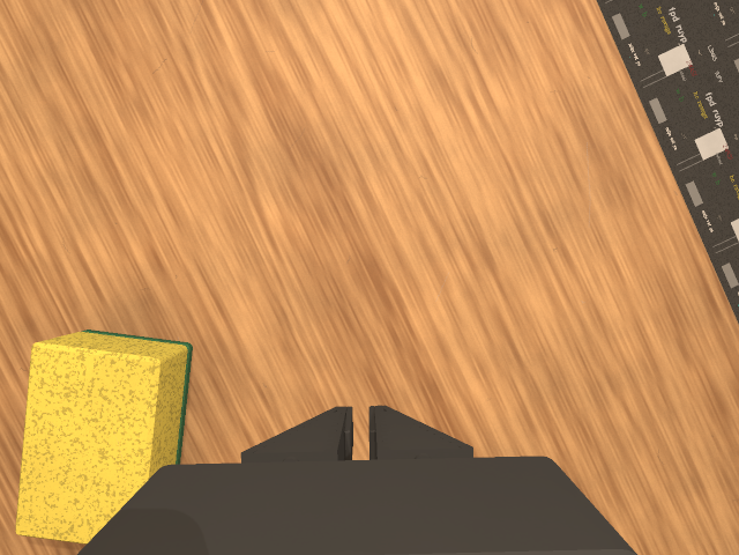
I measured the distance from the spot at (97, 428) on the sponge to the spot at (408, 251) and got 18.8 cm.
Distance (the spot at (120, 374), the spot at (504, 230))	22 cm
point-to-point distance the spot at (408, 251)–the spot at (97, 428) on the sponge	18.8 cm
